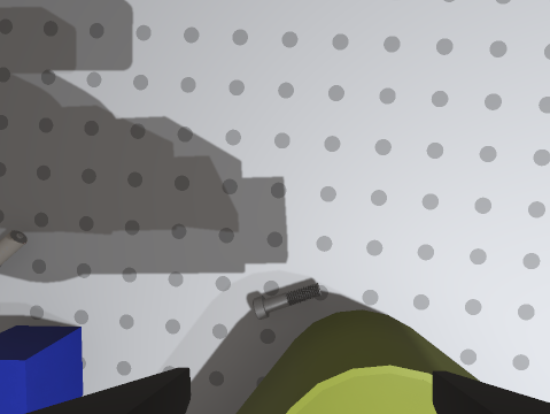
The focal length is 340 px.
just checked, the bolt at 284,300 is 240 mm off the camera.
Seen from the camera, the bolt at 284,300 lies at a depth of 240 mm.
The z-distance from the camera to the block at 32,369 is 219 mm.
